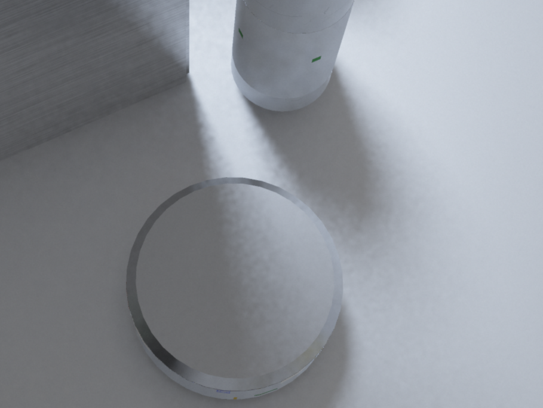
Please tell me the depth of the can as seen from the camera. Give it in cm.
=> 40.4 centimetres
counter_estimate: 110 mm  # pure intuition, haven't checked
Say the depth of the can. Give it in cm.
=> 40.4 centimetres
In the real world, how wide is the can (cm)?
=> 8.4 centimetres
